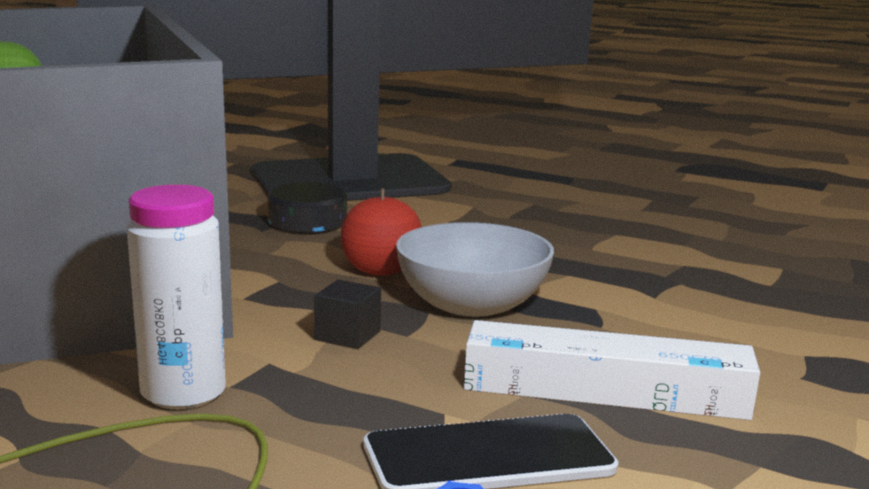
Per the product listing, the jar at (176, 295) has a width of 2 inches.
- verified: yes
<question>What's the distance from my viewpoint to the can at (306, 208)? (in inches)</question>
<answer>37</answer>
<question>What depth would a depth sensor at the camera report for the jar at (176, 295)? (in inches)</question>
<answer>24</answer>
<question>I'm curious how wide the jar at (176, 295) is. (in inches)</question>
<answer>2</answer>
